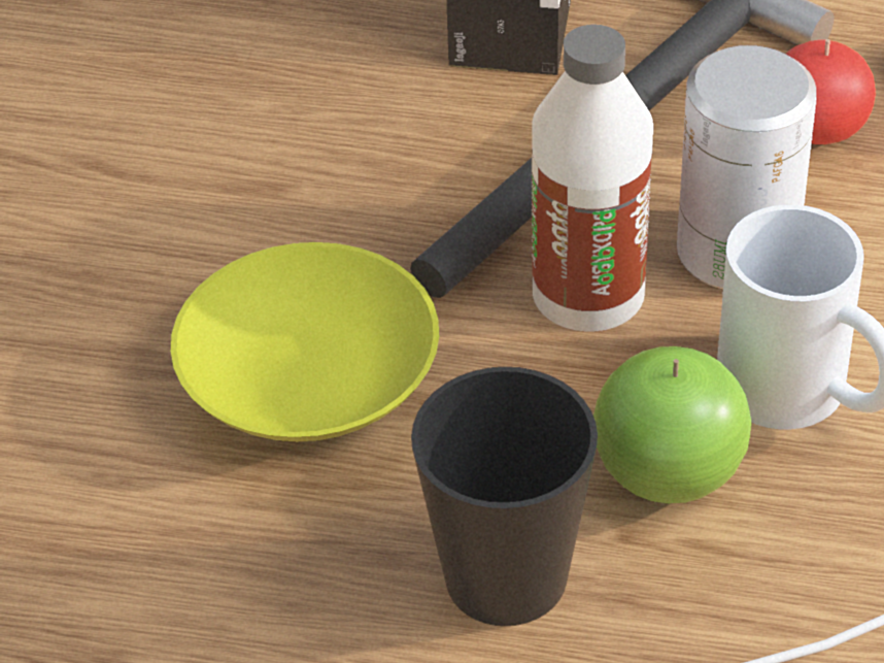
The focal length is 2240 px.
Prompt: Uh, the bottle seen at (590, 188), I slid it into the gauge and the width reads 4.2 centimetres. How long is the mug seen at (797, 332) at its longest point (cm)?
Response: ~8 centimetres

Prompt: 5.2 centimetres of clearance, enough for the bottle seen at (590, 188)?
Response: yep

